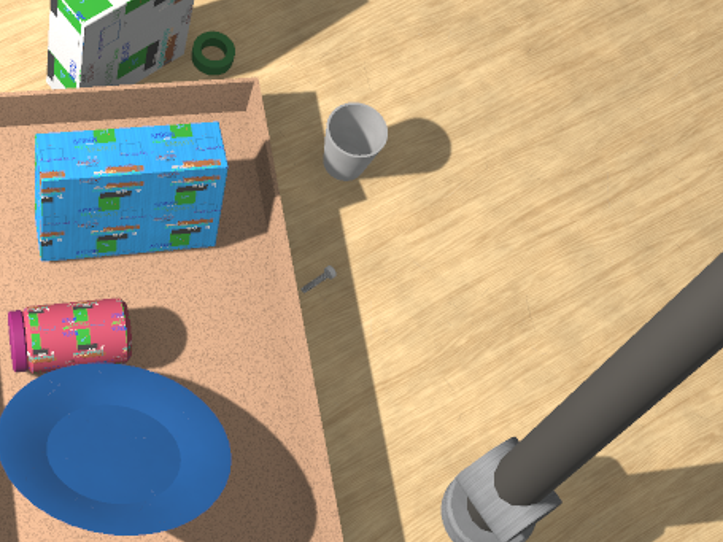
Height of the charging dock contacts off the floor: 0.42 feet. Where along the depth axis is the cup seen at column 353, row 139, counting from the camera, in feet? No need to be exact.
6

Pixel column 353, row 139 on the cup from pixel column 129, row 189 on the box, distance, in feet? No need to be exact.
1

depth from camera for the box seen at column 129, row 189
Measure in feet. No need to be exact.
6

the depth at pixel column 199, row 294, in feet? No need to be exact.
6

